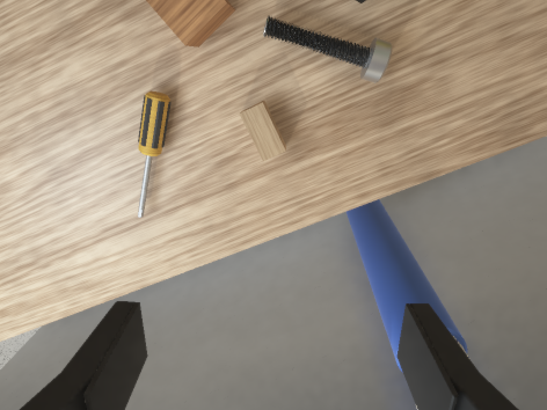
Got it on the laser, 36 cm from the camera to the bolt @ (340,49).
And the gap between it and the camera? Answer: 36 cm
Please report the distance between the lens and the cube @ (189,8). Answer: 33.2 cm
